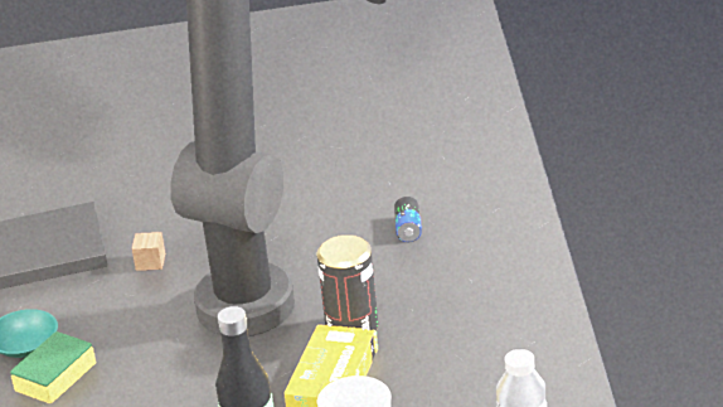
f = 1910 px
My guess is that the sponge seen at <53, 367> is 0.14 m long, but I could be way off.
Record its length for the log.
0.1 m end to end.

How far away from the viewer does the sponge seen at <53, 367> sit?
About 2.39 m from the camera.

